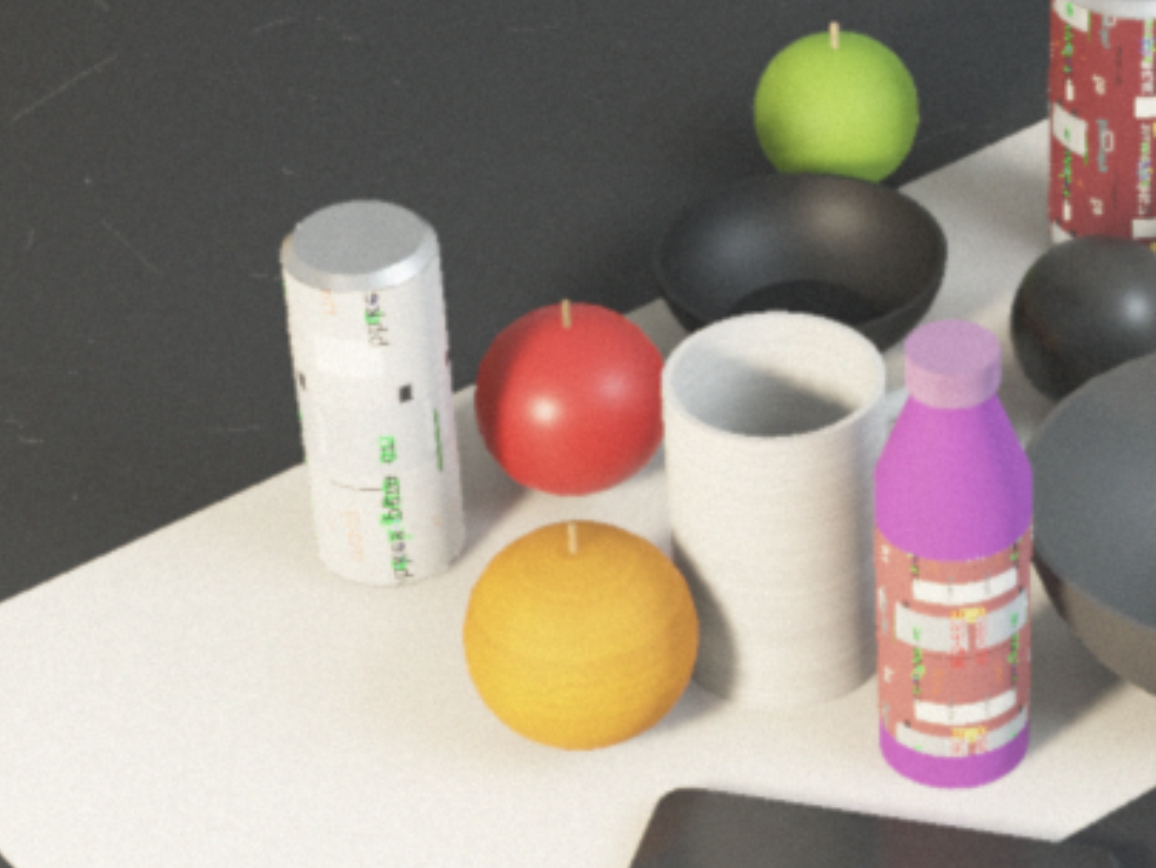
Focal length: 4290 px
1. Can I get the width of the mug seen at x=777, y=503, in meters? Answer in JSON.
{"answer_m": 0.07}
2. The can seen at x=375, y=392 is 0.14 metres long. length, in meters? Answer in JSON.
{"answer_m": 0.14}
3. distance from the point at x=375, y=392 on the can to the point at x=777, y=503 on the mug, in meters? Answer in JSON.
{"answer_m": 0.15}
